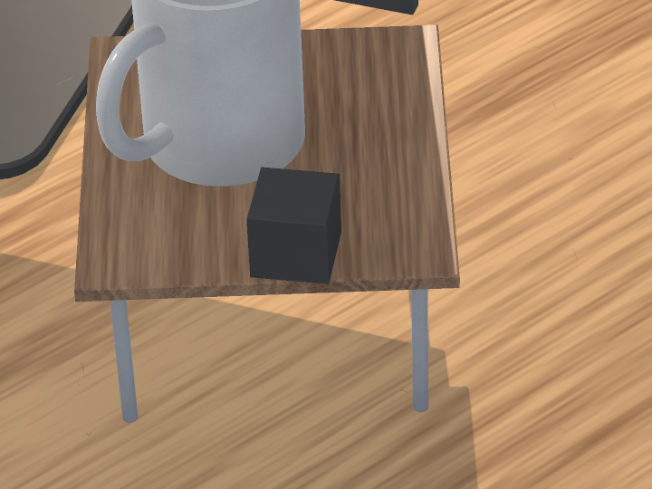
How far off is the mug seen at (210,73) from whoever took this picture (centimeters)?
122.6
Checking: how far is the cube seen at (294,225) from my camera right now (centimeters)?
119.8
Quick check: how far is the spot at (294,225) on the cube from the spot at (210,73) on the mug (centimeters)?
7.9
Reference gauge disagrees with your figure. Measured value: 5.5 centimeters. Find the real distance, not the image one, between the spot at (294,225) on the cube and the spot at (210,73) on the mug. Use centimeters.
5.5
